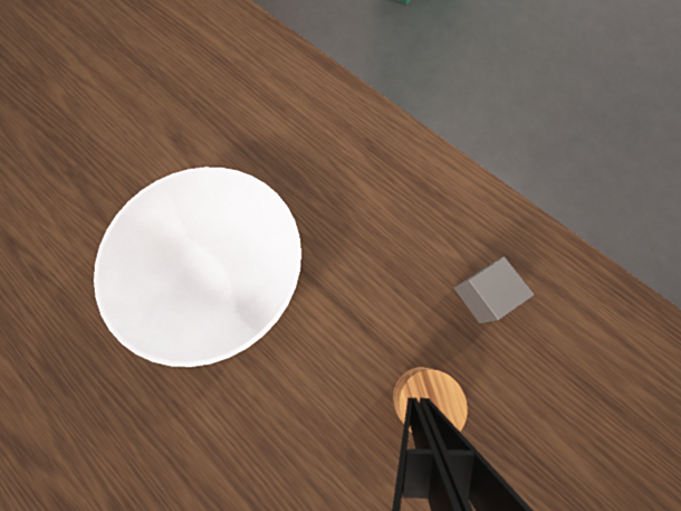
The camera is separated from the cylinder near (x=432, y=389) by 22.3cm.
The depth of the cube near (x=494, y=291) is 23.5cm.
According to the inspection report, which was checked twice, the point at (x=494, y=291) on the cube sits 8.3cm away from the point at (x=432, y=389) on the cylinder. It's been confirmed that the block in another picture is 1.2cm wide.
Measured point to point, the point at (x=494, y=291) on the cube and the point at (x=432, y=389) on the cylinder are 8.3cm apart.
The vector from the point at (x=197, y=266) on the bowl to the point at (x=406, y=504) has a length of 24cm.
